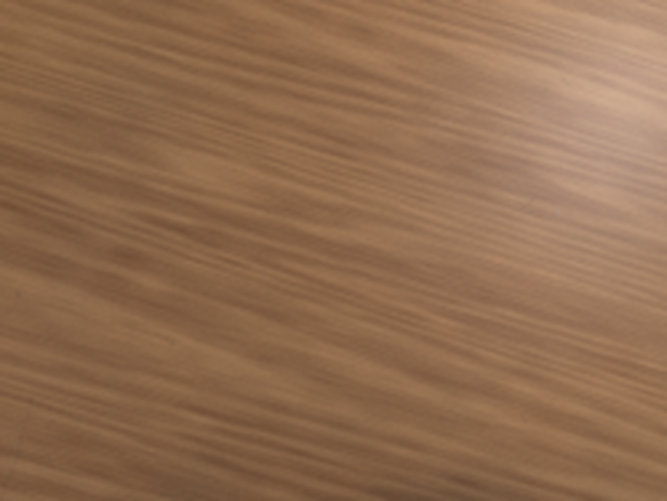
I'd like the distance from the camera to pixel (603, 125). 0.224 m.
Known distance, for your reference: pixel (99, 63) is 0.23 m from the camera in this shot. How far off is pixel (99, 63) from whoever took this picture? 0.23 m.
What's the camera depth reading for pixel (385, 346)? 0.206 m.
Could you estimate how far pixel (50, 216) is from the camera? 0.217 m.
